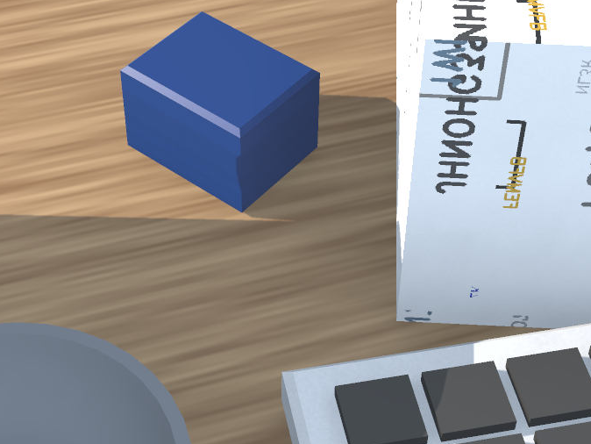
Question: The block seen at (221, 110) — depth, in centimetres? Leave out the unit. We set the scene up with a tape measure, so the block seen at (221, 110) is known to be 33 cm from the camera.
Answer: 33

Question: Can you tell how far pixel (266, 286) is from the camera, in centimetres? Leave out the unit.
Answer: 32.9

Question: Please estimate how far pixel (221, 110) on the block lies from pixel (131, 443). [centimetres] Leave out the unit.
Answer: 8.6

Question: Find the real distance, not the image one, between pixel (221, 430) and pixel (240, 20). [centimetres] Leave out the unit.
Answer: 14.4

